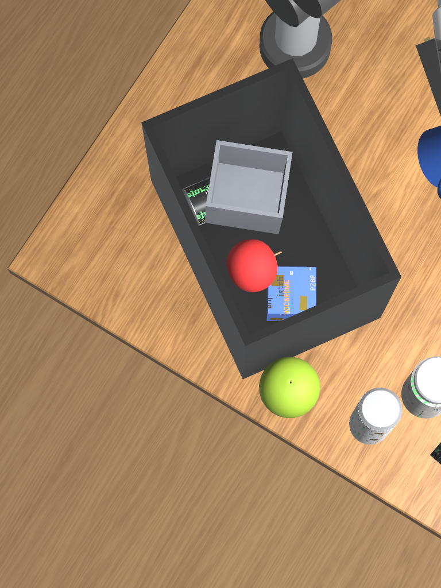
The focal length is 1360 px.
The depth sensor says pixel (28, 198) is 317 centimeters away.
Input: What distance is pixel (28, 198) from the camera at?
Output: Based on your figure, 317 centimeters.
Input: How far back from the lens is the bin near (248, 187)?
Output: Depth: 203 centimeters.
